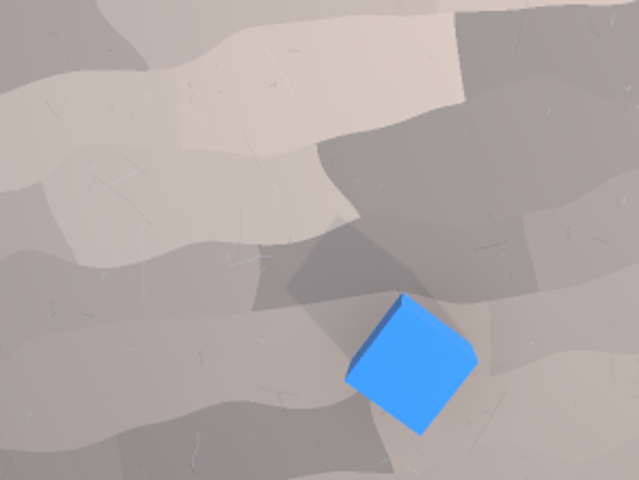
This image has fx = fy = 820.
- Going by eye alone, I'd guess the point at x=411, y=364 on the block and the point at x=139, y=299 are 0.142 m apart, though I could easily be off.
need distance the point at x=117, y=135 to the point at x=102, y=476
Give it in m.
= 0.155
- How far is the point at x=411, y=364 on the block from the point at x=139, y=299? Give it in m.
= 0.129
